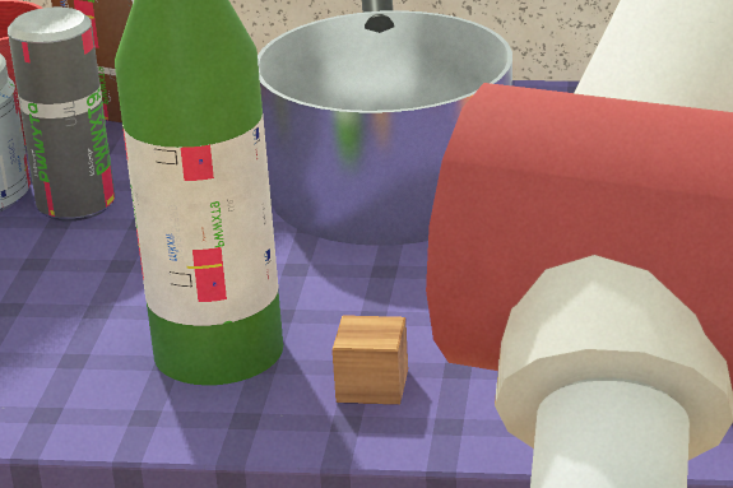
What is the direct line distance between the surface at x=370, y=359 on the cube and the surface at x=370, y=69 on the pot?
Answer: 34.7 centimetres.
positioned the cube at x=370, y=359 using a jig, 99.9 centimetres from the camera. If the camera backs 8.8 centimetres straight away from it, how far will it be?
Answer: 108.7 centimetres.
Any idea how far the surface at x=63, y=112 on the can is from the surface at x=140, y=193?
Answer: 21.1 centimetres.
